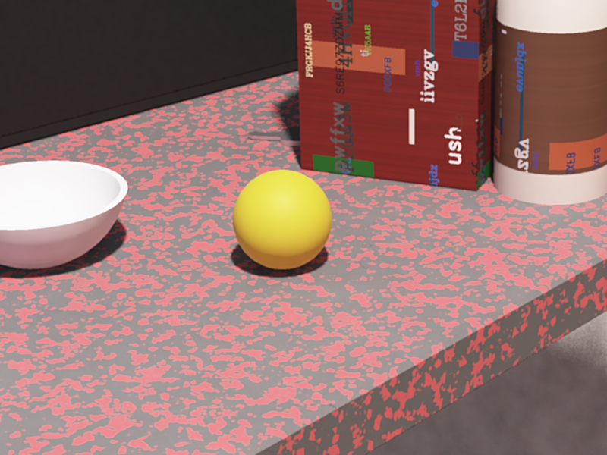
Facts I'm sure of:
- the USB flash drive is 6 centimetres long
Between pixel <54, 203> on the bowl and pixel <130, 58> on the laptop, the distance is 16 centimetres.
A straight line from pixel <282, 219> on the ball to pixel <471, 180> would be 14 centimetres long.
